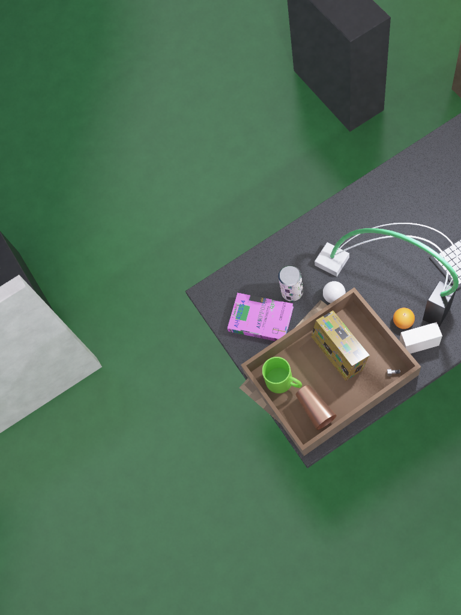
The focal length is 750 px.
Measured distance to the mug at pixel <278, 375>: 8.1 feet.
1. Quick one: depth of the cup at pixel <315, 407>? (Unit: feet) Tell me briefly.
7.7 feet from the camera.
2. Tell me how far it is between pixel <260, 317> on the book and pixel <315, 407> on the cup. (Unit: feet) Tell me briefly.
It comes to 1.2 feet.
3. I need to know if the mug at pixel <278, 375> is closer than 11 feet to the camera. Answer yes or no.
yes
